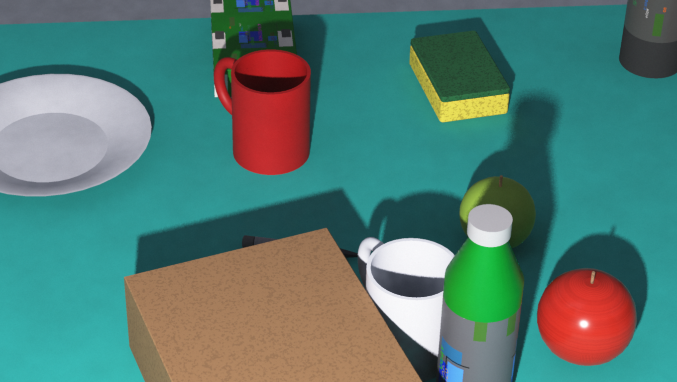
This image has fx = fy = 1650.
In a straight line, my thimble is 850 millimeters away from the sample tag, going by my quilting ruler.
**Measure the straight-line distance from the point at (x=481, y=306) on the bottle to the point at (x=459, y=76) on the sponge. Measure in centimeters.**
42.1 centimeters

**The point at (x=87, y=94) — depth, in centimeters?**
149.9 centimeters

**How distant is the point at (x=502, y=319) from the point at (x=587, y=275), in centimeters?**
12.2 centimeters

